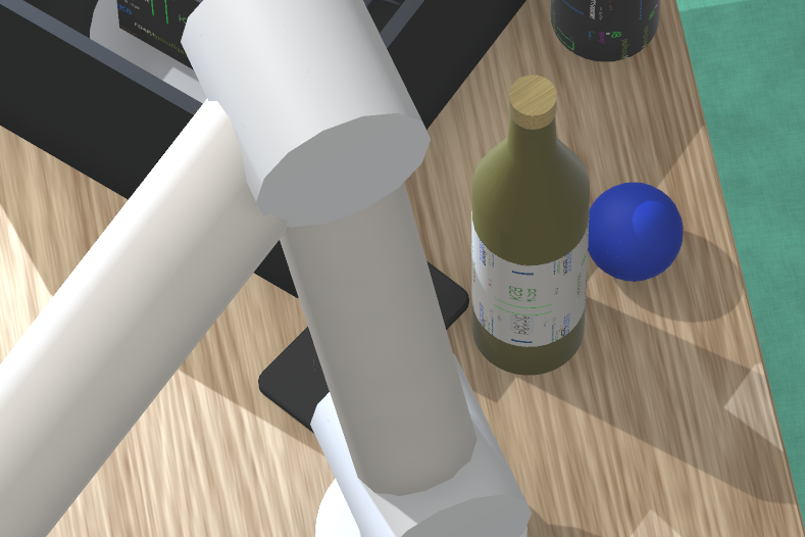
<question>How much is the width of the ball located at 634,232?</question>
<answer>0.06 meters</answer>
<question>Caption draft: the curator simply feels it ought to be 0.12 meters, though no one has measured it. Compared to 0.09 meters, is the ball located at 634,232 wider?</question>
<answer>No</answer>
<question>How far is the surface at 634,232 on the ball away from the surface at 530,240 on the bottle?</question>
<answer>0.16 meters</answer>
